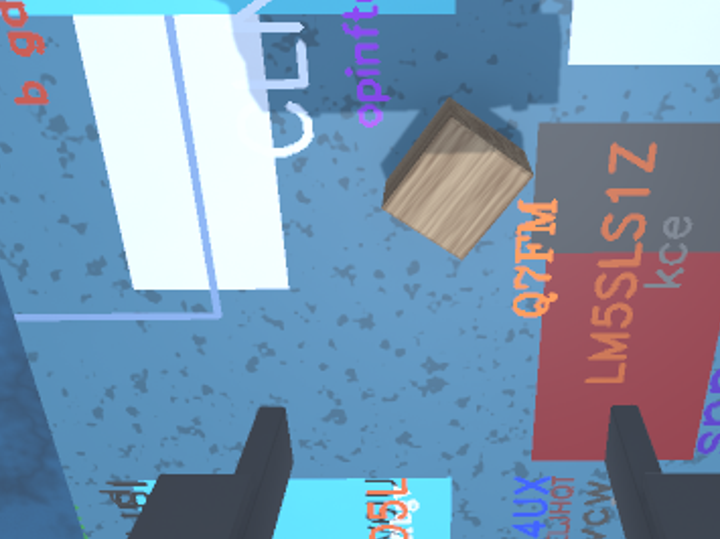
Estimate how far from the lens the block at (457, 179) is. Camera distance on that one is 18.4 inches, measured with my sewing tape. 18.4 inches
